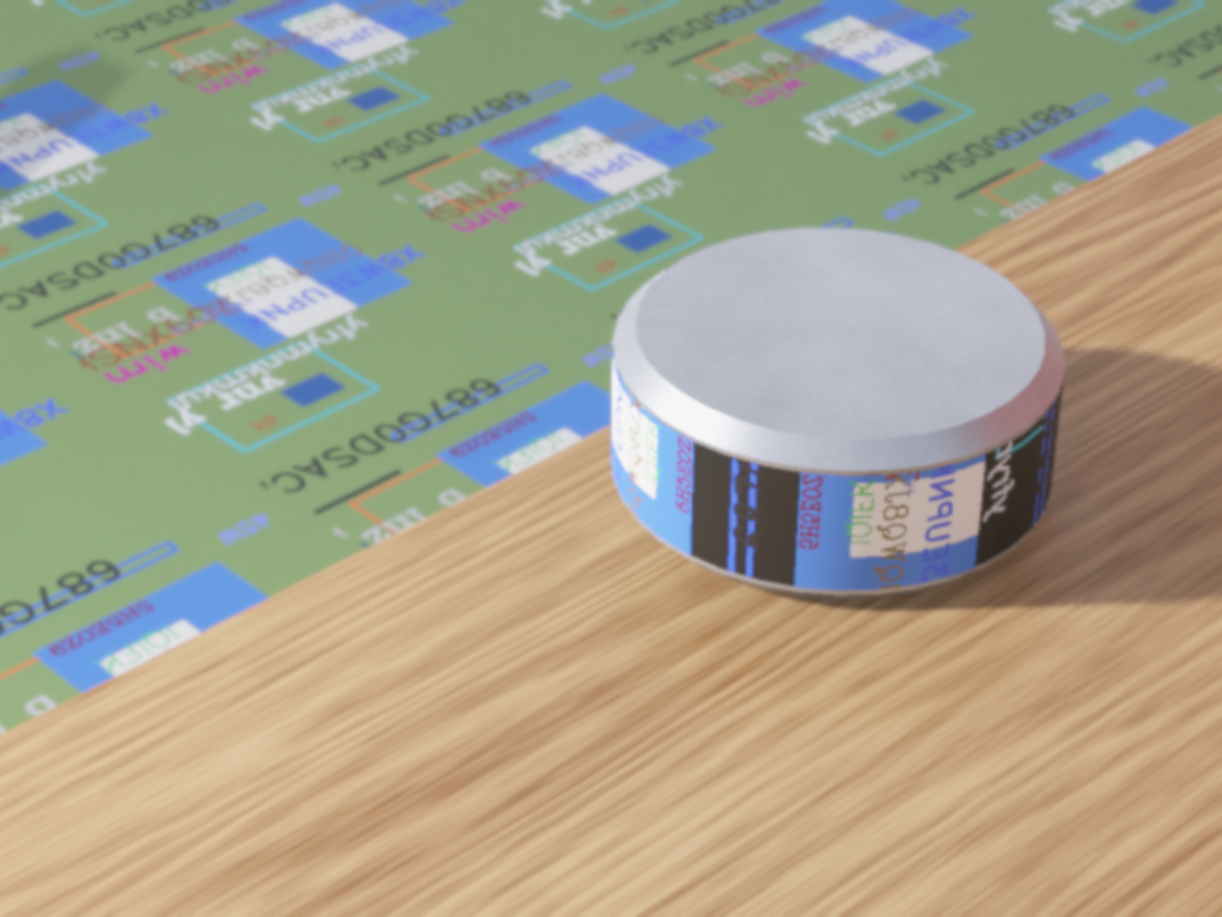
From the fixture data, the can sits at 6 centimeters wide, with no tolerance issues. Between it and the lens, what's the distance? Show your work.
Real size ≈ 6.0 cm (from the question)
Edge pixels: (611, 407), (1058, 419)
Size in pixels = sqrt((1058 - 611)^2 + (419 - 407)^2) = 447 px
Focal length ≈ 2860 px
Depth = focal length * real size / size in pixels = 2860 * 6.0 / 447 = 38.4 cm
